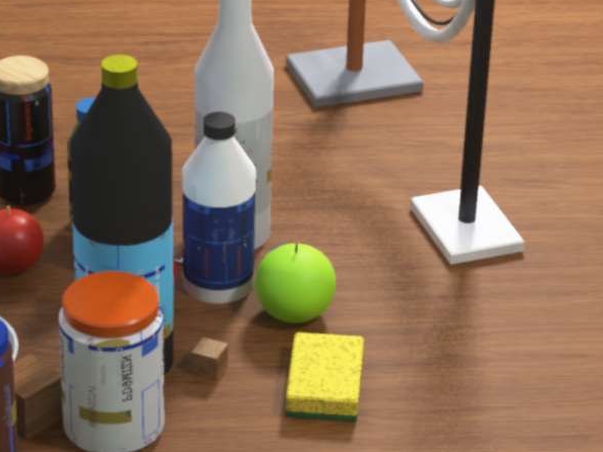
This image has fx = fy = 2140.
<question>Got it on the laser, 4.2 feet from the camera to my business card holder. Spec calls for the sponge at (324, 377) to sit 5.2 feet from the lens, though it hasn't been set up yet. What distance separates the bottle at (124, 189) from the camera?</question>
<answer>around 6 feet</answer>
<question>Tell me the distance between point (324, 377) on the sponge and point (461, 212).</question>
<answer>around 1 foot</answer>
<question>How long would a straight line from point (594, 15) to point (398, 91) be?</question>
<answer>around 1 foot</answer>
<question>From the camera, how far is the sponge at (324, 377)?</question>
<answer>around 6.3 feet</answer>
